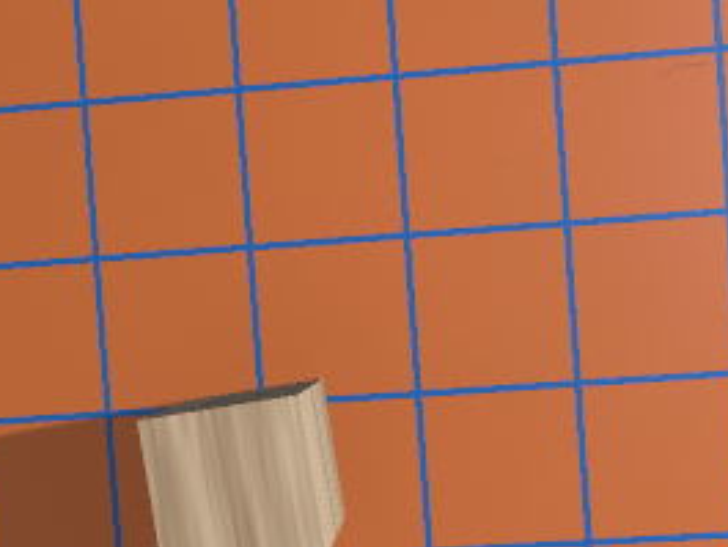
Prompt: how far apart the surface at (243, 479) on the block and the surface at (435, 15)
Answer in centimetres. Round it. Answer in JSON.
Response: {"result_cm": 9}

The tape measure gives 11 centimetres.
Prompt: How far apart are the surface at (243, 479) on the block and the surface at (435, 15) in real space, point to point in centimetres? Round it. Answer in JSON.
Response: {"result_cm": 11}

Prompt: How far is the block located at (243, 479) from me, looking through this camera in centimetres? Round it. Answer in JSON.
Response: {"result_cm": 18}

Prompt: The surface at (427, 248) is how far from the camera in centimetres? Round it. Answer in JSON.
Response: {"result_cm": 21}

